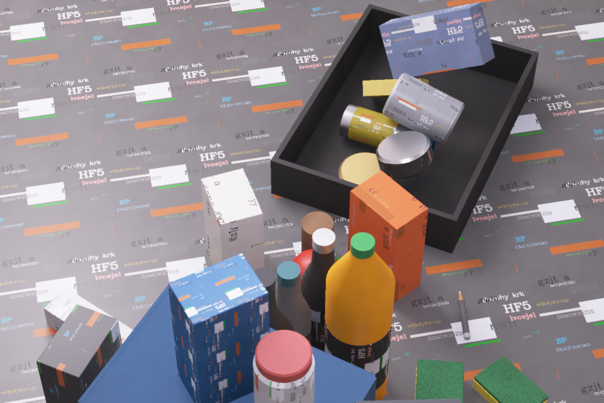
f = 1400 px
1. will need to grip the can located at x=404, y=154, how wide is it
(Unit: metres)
Looks like 0.08 m.
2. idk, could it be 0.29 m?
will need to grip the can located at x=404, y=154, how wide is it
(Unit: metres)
It's about 0.08 m across.
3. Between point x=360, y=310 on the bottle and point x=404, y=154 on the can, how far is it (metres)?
roughly 0.43 m
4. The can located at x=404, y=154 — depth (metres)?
About 2.12 m.
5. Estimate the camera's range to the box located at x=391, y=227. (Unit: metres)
The depth is 1.92 m.
